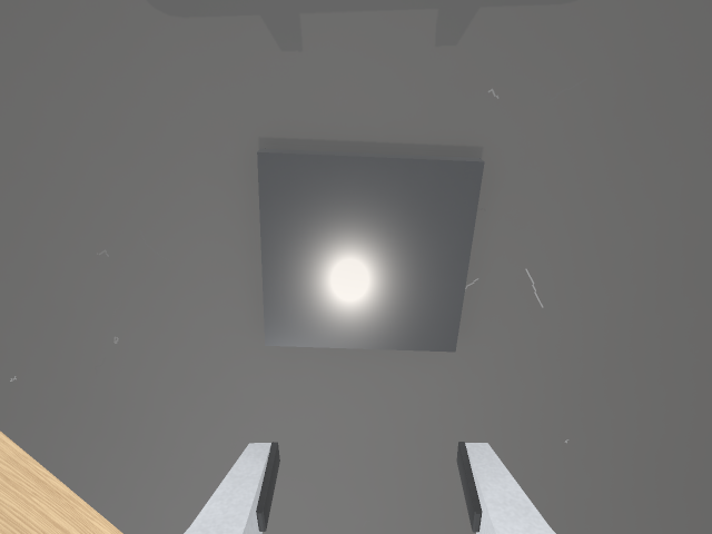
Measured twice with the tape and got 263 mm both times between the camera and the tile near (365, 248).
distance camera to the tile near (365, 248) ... 263 mm
